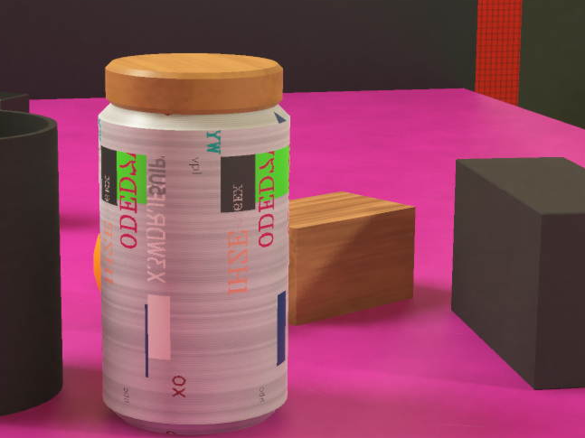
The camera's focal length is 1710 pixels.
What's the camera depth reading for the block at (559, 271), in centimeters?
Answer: Along the camera's viewing axis, the block at (559, 271) is 68.7 centimetres out.
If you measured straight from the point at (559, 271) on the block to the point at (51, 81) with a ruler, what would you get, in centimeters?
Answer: Between the point at (559, 271) on the block and the point at (51, 81), the distance is 89.6 centimetres.
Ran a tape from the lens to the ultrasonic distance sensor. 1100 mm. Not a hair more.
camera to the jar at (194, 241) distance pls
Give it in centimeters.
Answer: Seen from the camera, the jar at (194, 241) lies at a depth of 61.8 centimetres.
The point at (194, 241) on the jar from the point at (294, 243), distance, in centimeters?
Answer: The point at (194, 241) on the jar and the point at (294, 243) are 16.9 centimetres apart.
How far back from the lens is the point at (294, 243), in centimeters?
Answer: The camera is separated from the point at (294, 243) by 78.3 centimetres.
